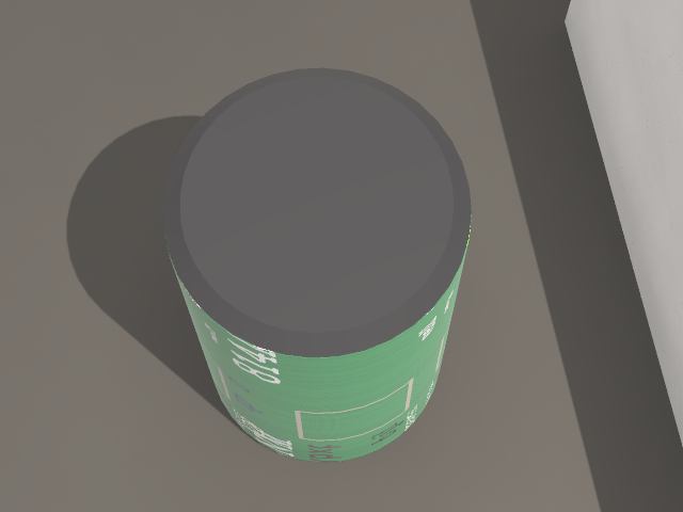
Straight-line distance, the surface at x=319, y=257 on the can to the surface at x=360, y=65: 16 cm.
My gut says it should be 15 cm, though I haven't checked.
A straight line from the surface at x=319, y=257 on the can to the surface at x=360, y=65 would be 16 cm long.
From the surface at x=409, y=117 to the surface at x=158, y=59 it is 16 cm.
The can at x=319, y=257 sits 31.5 cm from the camera.
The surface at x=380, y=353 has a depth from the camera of 32.1 cm.
